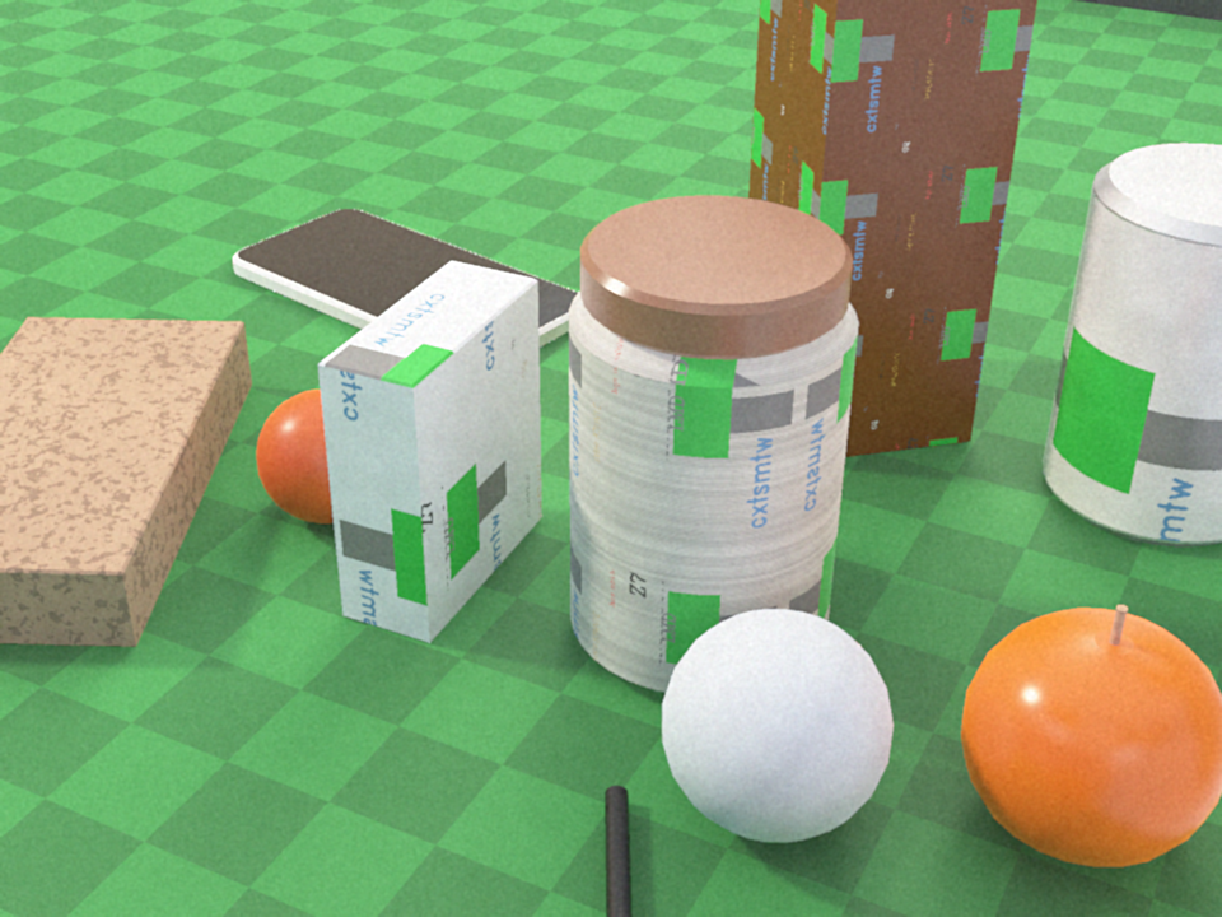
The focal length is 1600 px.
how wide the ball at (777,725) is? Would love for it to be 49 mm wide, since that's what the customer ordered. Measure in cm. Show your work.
Depth ≈ 38.2 cm
Endpoints: (694, 643), (858, 807)
Apparent size = √((858 - 694)² + (807 - 643)²) = 232 px
Actual size = depth · apparent size / focal length = 38.2 · 232 / 1600 = 5.5 cm
